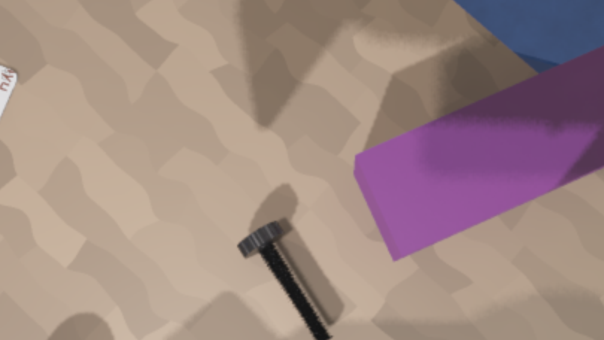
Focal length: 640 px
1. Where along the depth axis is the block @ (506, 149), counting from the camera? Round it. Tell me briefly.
The distance from the camera to the block @ (506, 149) is 17 cm.
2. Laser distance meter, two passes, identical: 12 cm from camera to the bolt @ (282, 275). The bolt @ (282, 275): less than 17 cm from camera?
Yes.
